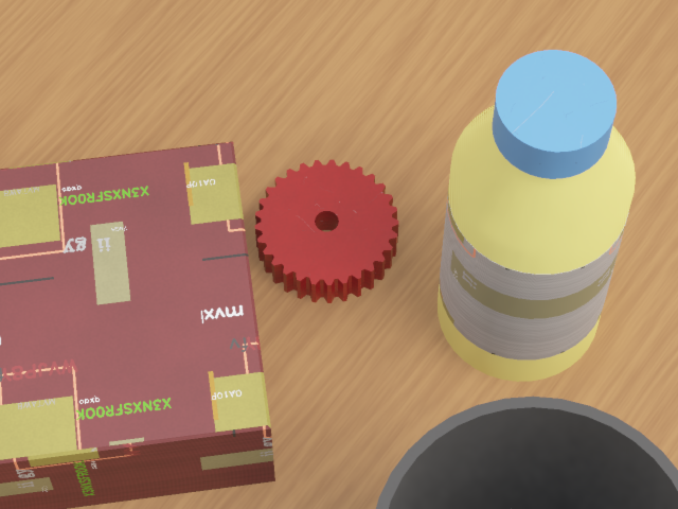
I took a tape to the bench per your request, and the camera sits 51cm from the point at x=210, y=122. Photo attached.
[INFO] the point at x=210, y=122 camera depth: 51cm
